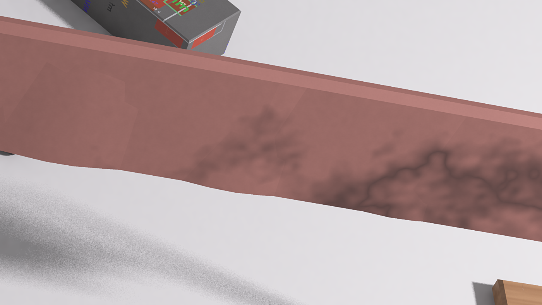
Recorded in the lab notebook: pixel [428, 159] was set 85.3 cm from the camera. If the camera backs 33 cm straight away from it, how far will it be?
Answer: 118.3 cm
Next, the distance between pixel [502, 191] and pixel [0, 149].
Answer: 22.3 cm
